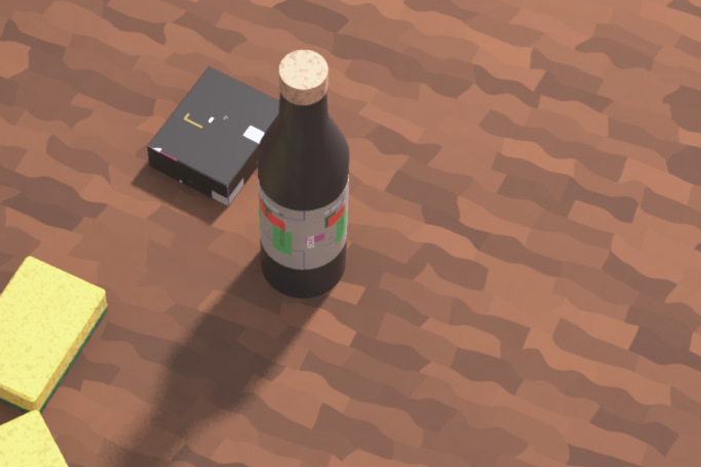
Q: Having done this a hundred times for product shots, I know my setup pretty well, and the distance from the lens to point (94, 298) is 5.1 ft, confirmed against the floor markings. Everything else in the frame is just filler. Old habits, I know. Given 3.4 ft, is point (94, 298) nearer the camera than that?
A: no
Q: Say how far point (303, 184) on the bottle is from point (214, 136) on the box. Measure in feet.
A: 0.6 ft
